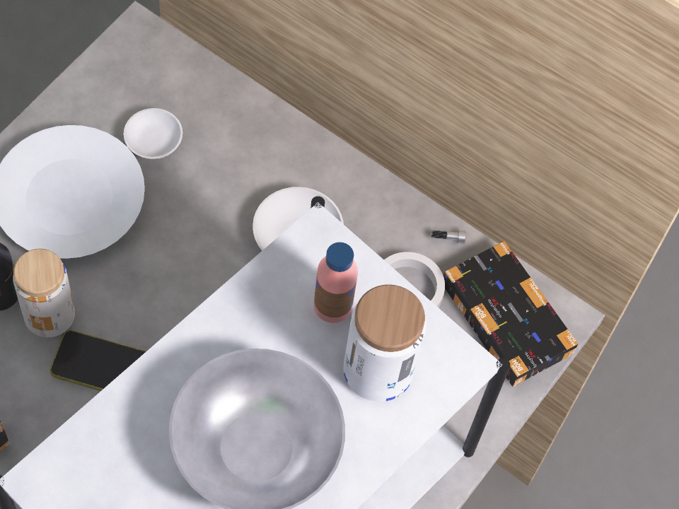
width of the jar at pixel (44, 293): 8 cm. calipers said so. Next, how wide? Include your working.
Physical span = 8.0 cm (given)
Answer: 8.0 cm
